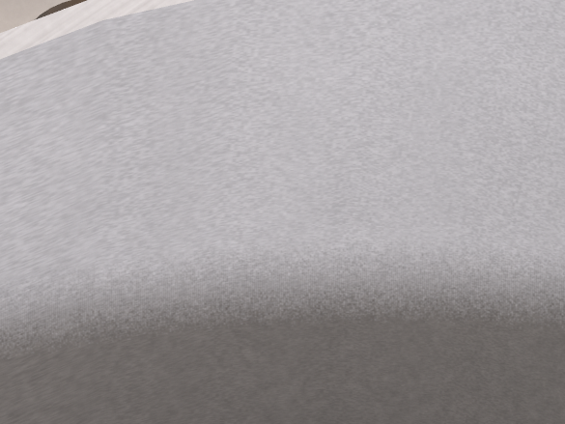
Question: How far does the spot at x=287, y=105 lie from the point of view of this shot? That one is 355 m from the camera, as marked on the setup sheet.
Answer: It looks closer to 355 millimetres, so I'd double-check that 355 m.

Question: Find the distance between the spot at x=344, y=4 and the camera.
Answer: 343 millimetres.

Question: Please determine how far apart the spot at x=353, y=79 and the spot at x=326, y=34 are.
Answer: 9 millimetres.

